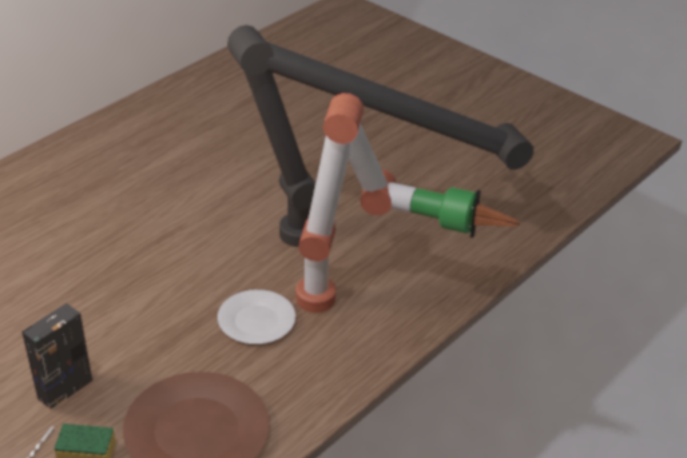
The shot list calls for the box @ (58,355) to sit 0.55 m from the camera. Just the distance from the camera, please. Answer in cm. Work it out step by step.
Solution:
True span: about 10.0 cm
Edge pixels: (30, 363), (86, 350)
Span in pixels = sqrt((86 - 30)^2 + (363 - 350)^2) = 57 px
Focal length: about 1080 px
Depth = focal length * true span / span in pixels = 1080 * 10.0 / 57 = 189.5 cm
